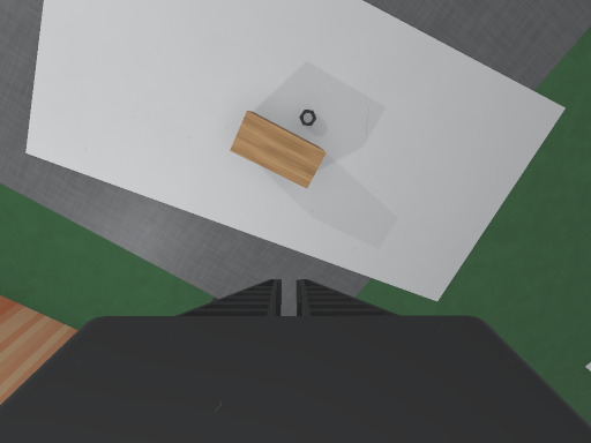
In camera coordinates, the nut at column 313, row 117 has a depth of 379 mm.
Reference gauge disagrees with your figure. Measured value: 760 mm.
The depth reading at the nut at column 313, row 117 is 760 mm.
